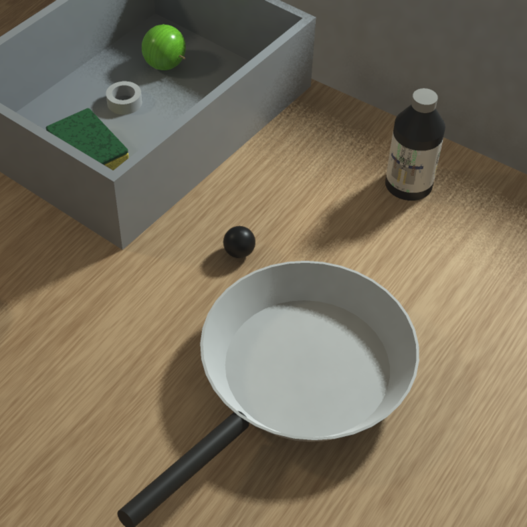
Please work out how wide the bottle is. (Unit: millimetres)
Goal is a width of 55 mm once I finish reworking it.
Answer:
61
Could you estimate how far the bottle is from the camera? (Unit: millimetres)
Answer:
1238
